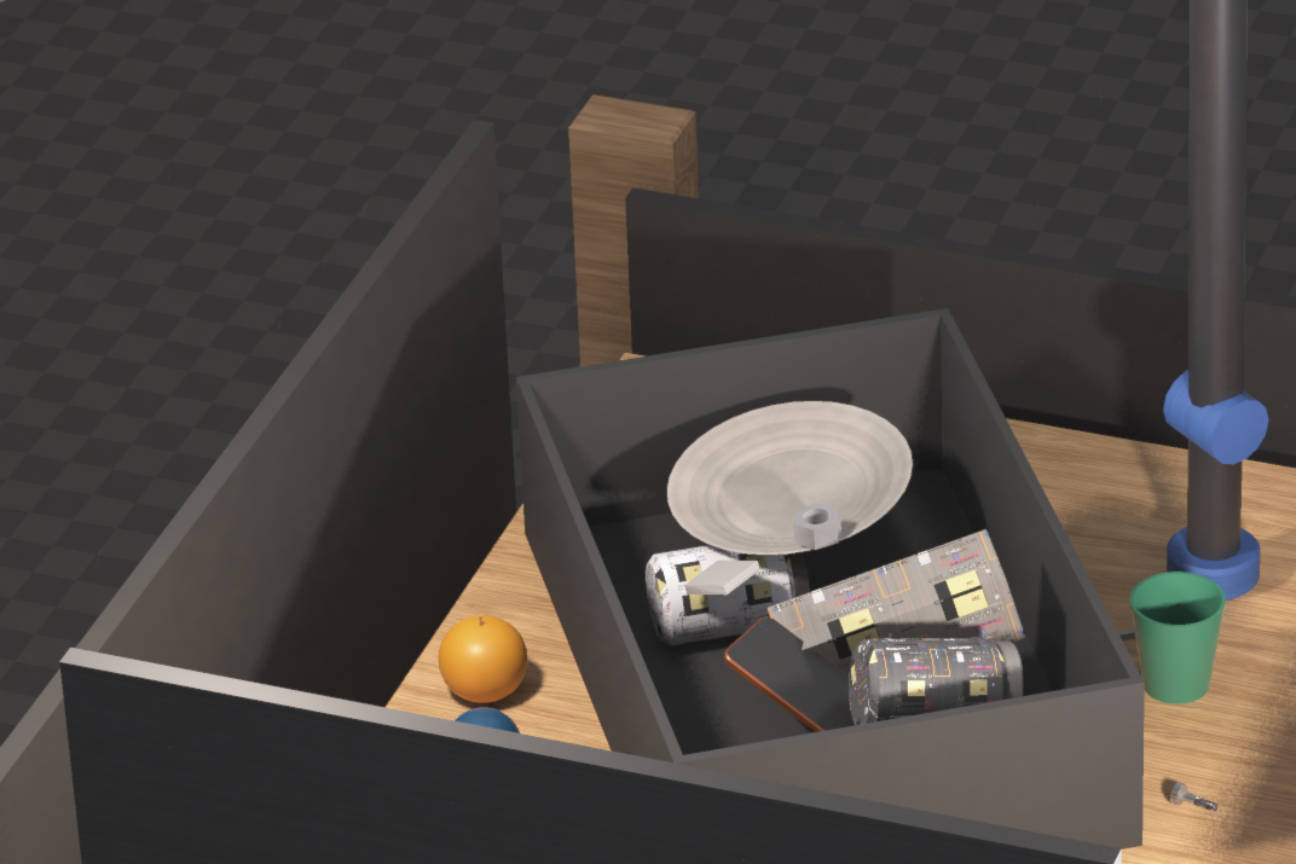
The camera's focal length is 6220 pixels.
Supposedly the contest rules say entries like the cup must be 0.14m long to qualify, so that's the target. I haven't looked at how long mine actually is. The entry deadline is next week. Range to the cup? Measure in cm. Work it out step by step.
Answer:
Physical span ≈ 11.5 cm
Edge pixels: (1178, 572), (1178, 703)
Span in pixels = 703 − 572 = 131 px
Distance = focal length × physical span ÷ span in pixels = 6220 × 11.5 ÷ 131 = 546.0 cm
